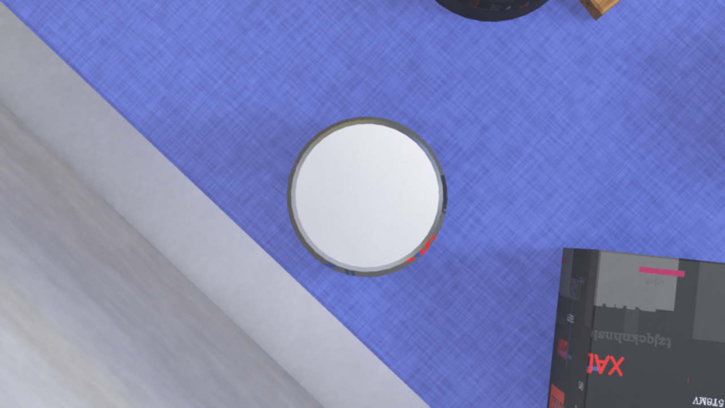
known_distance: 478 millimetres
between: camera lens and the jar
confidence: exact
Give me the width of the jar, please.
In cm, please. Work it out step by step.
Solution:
Distance = 47.8 cm (as stated)
Endpoints: (286, 196), (447, 196)
Size in pixels = 447 − 286 = 161 px
Focal length ≈ 1520 px
Real size = distance × size in pixels ÷ focal length = 47.8 × 161 ÷ 1520 = 5.1 cm
